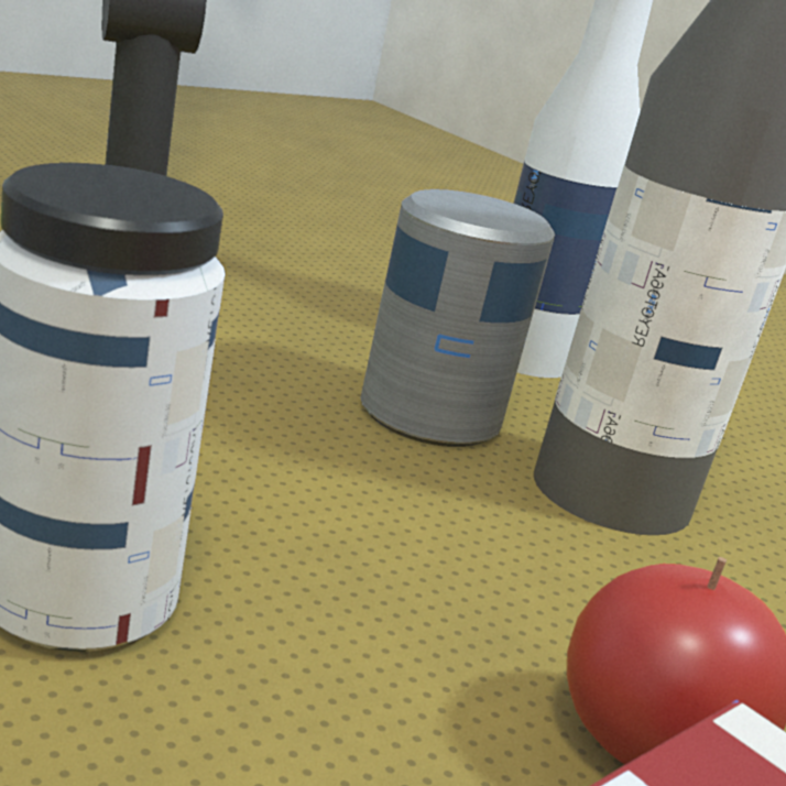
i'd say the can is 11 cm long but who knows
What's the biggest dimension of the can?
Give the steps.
Distance from the camera: about 53.7 cm
Opposite edges: (422, 441), (483, 196)
Size in the image = sqrt((483 - 422)^2 + (441 - 196)^2) = 252 px
Focal length: about 1110 px
Real size = distance from the camera * size in the image / focal length = 53.7 * 252 / 1110 = 12.2 cm
